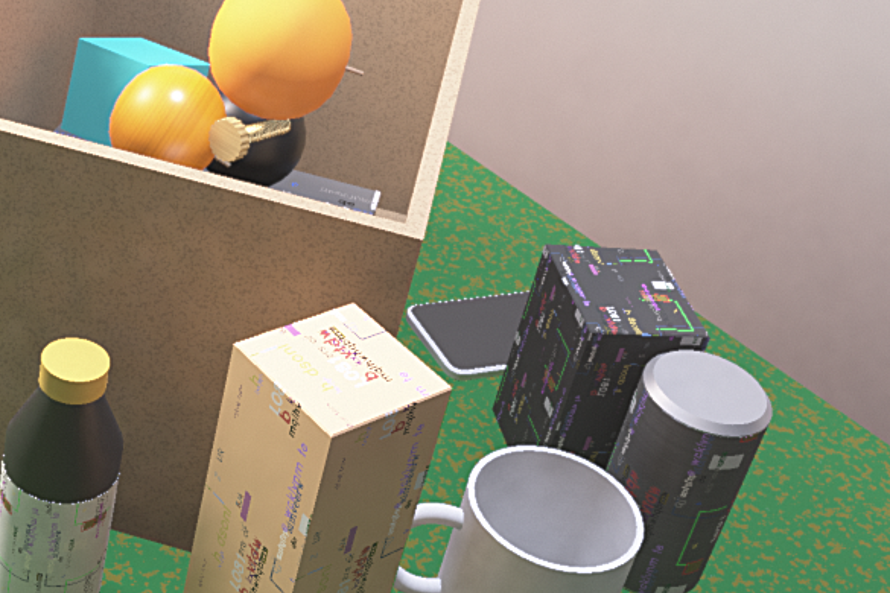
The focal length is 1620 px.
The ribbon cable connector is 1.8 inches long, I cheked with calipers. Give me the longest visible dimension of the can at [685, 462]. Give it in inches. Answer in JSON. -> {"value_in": 5.2}
